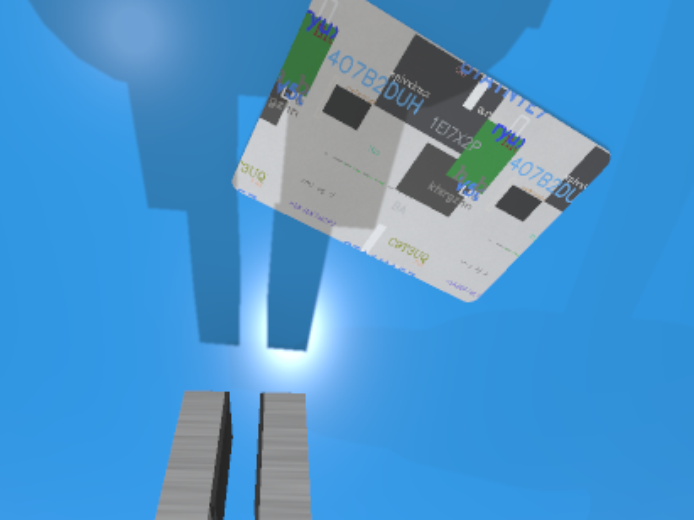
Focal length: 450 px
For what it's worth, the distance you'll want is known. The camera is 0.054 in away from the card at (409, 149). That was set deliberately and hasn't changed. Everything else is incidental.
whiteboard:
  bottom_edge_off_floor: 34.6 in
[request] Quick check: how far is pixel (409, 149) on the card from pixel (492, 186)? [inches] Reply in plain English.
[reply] Estimated: 1 in.
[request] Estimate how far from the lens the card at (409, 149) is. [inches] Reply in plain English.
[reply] Roughly 5 in. The 0.054 in figure must have the wrong number or unit.
